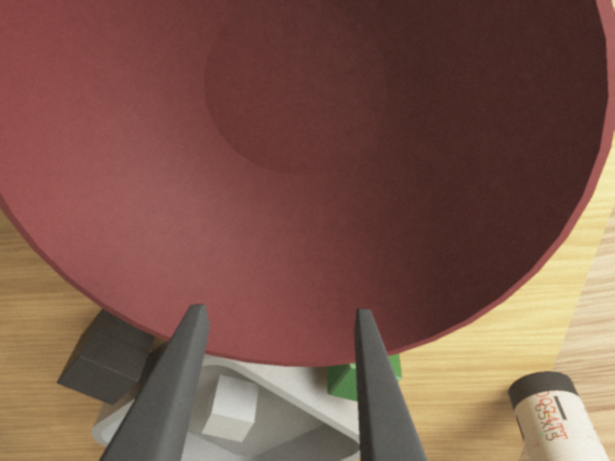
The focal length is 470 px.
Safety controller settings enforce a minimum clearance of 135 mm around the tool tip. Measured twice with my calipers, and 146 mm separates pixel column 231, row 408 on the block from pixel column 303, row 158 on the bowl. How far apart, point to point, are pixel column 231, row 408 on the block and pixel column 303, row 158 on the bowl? 146 mm.
